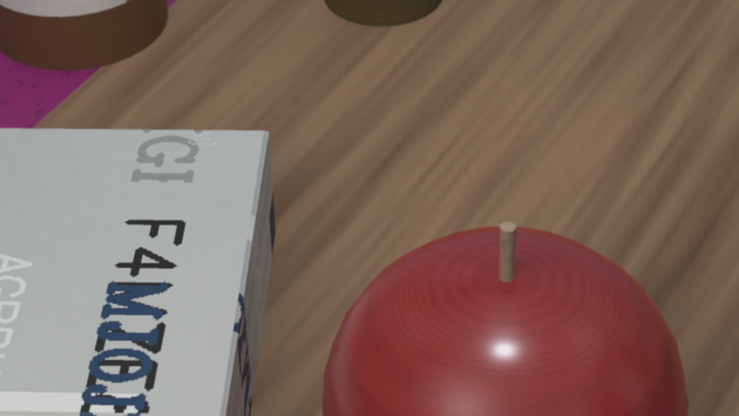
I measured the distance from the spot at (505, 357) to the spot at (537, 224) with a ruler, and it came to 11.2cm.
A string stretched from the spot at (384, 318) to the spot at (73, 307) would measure 6.8cm.
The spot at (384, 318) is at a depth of 31.2cm.
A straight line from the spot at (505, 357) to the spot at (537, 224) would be 11.2cm long.
